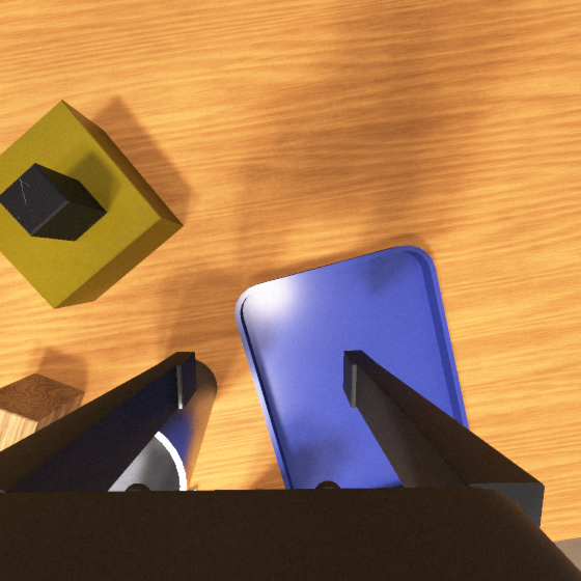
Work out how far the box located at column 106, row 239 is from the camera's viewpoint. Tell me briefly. Around 0.169 m.
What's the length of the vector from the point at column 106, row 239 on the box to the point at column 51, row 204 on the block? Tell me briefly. Roughly 0.035 m in a straight line.
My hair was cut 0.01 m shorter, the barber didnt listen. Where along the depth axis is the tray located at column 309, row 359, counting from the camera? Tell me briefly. Approximately 0.217 m.
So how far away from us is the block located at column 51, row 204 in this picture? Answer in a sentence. That's 0.136 m.
